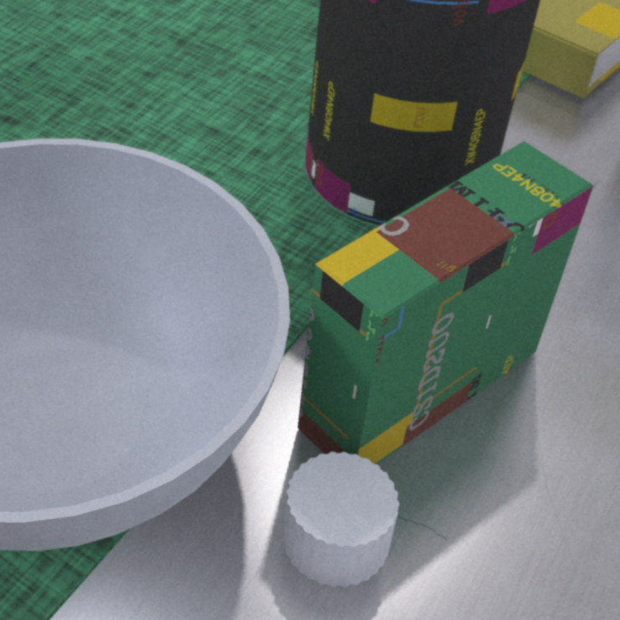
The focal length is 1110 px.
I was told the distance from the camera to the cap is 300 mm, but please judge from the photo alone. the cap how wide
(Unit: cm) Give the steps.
Depth ≈ 31.4 cm
Endpoints: (284, 513), (394, 525)
Size in the image = √((394 − 284)² + (525 − 513)²) = 111 px
True size = depth × size in the image ÷ focal length = 31.4 × 111 ÷ 1110 = 3.1 cm
